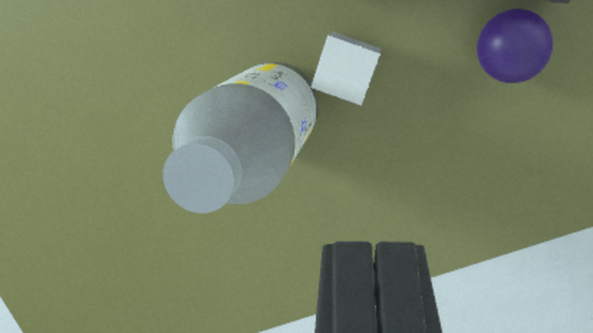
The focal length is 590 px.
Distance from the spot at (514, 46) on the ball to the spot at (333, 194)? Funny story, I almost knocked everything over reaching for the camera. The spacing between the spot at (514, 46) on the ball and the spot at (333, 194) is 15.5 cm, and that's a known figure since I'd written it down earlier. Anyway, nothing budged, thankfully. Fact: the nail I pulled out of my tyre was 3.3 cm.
15.5 cm
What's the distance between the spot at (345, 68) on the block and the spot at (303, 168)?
8.6 cm
